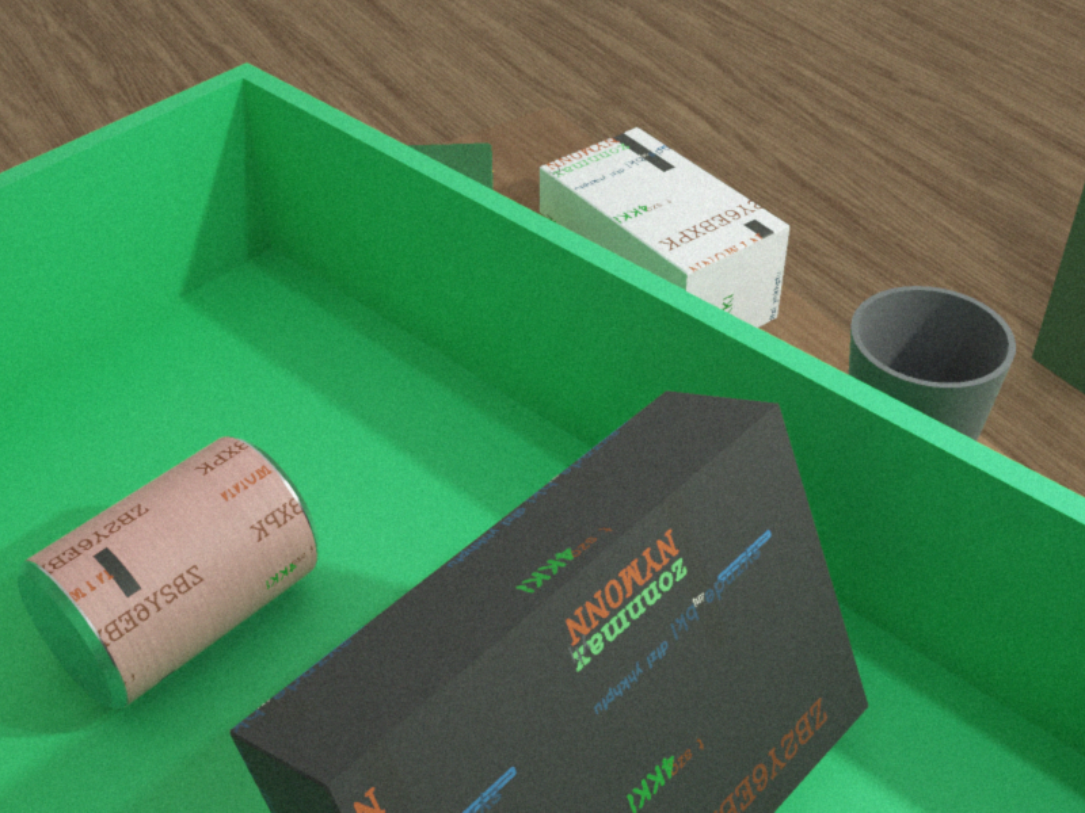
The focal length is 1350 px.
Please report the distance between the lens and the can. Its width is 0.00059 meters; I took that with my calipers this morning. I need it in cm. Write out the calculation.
0.00059 meters can't be right, so I'll go by the picture.
True size ≈ 7.1 cm
Edge pixels: (125, 497), (219, 637)
Size in pixels = √((219 − 125)² + (637 − 497)²) = 169 px
Distance from the camera = focal length × true size / size in pixels = 1350 × 7.1 / 169 = 56.7 cm
